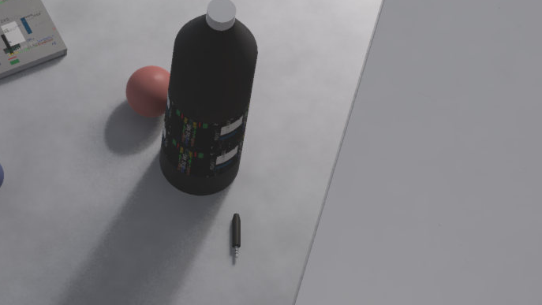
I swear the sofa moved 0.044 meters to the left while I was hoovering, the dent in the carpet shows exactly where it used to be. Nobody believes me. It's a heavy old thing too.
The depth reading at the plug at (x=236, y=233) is 4.3 meters.
